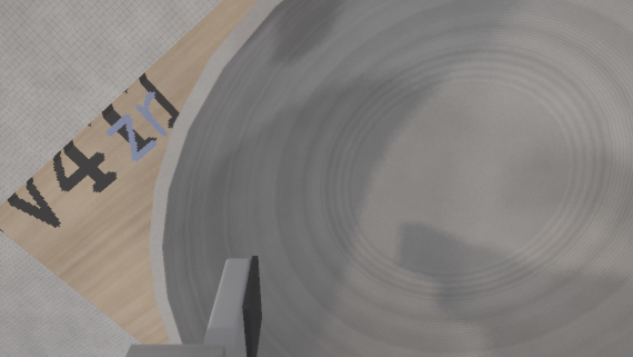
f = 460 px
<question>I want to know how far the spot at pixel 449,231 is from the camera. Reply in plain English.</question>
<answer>The z-distance from the camera to the spot at pixel 449,231 is 17 centimeters.</answer>
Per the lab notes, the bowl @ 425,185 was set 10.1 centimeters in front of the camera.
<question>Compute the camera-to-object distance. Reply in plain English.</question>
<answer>Along the camera's viewing axis, the bowl @ 425,185 is 10.1 centimeters out.</answer>
